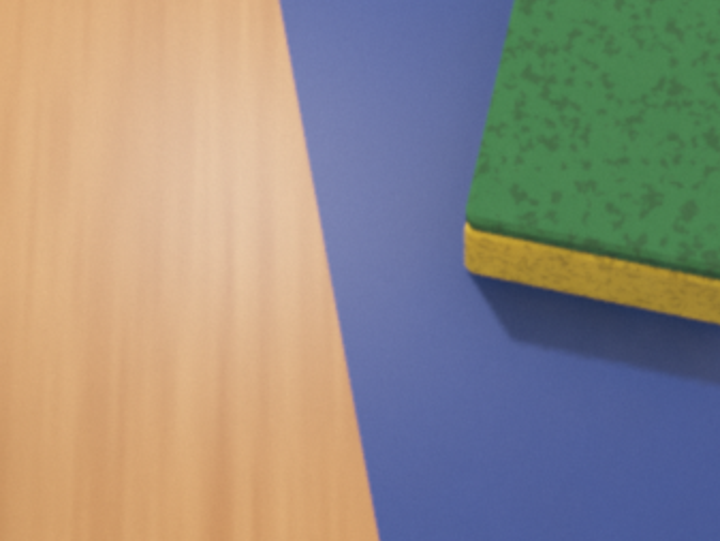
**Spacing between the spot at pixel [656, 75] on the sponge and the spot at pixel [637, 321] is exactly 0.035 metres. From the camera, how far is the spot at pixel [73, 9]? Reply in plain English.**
The distance from the camera to the spot at pixel [73, 9] is 0.201 metres.

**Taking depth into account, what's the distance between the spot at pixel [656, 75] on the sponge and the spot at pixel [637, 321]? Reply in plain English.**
Straight-line distance, the spot at pixel [656, 75] on the sponge to the spot at pixel [637, 321]: 0.035 metres.

